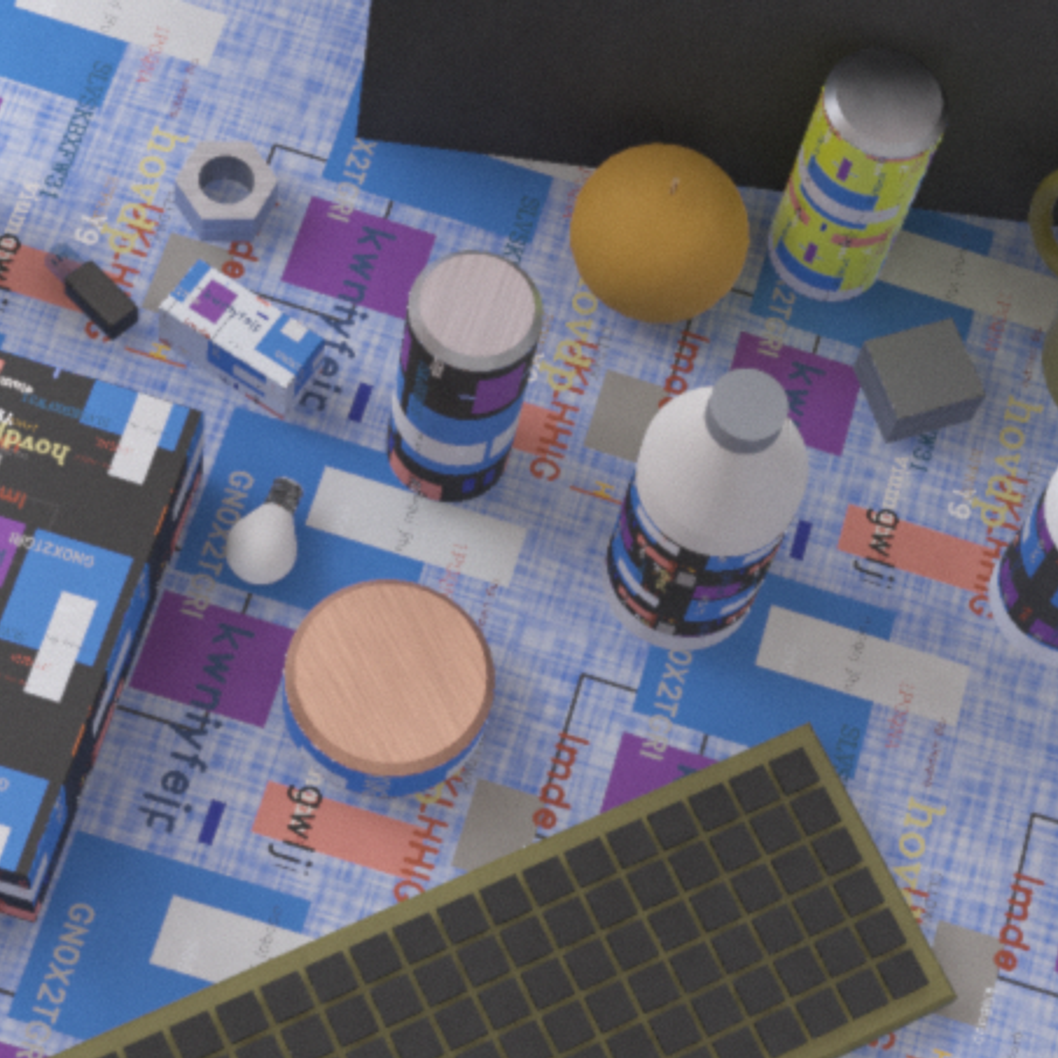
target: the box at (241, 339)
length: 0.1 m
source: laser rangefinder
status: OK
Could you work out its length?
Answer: 0.1 m.
